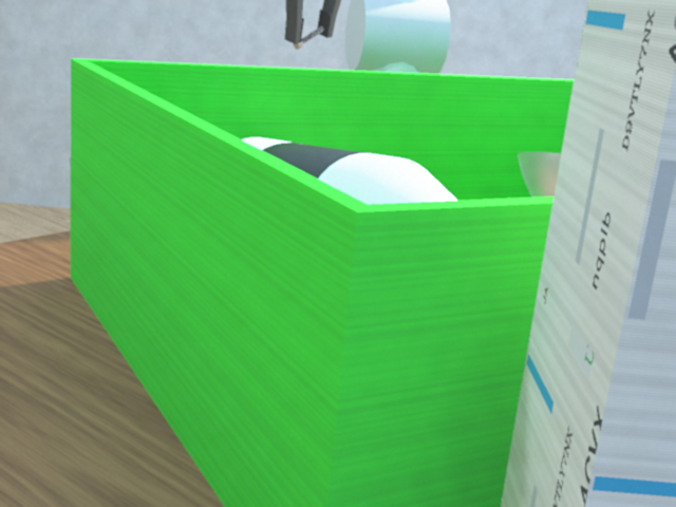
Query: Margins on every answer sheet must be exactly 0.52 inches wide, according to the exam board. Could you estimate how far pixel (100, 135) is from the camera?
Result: 15.9 inches.
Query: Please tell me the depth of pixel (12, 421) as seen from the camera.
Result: Estimated at 13 inches.
